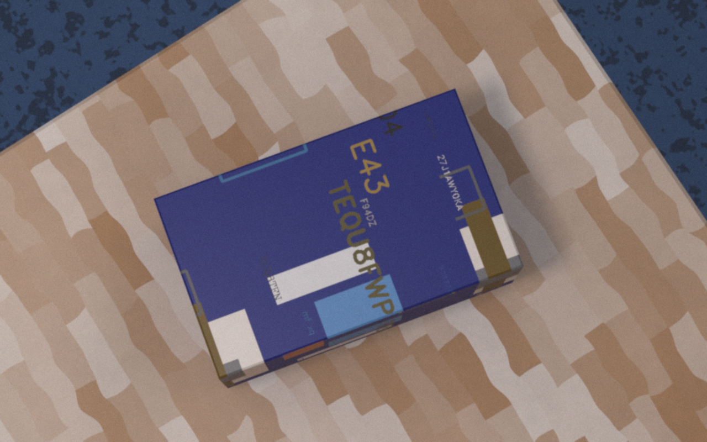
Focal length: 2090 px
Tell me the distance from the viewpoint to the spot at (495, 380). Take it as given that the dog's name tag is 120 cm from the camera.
Estimated at 87.4 cm.
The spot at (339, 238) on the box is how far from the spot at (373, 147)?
That's roughly 3.9 cm.
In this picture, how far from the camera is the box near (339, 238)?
Roughly 81.9 cm from the viewpoint.
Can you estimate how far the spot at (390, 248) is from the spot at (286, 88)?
Roughly 10.8 cm.
